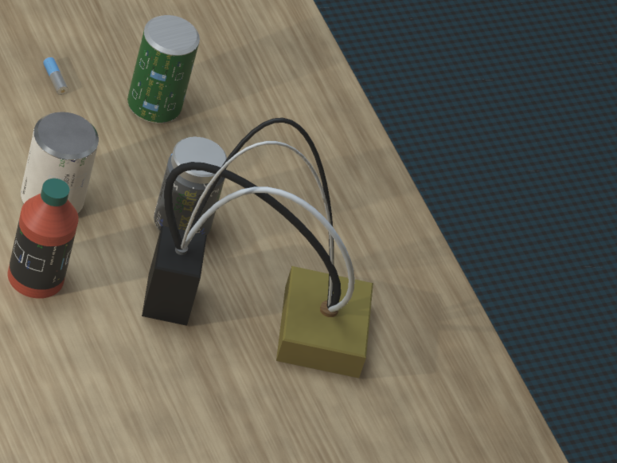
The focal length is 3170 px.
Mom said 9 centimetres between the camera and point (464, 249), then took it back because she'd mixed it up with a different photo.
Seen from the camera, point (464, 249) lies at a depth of 467 centimetres.
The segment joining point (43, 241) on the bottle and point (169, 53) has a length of 33 centimetres.
